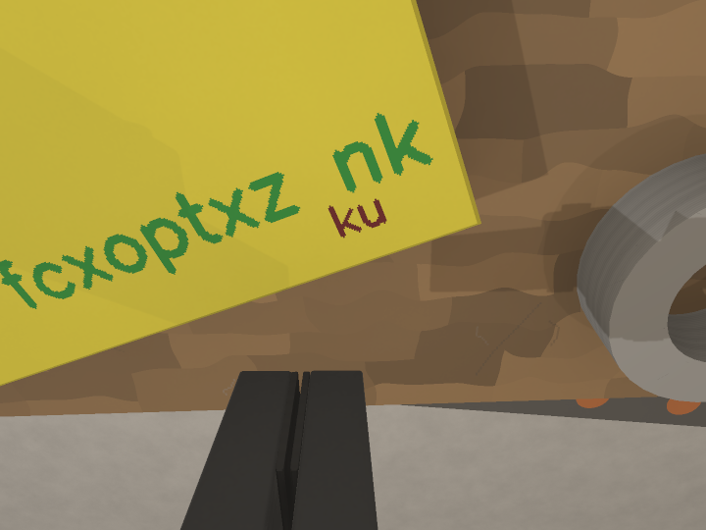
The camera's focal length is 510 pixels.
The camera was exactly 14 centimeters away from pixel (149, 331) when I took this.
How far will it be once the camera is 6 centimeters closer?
8 centimeters
